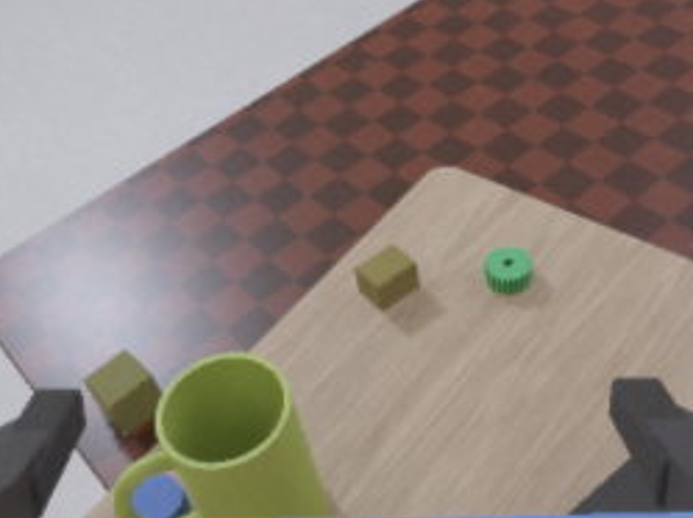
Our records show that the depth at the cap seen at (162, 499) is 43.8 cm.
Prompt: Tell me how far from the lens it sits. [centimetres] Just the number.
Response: 43.8

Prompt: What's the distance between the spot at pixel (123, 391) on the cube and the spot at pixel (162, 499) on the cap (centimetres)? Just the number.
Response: 6.4

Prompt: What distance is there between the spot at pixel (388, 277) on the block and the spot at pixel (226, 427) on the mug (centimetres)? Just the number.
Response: 12.9

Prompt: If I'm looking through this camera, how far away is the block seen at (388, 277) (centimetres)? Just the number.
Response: 50.5

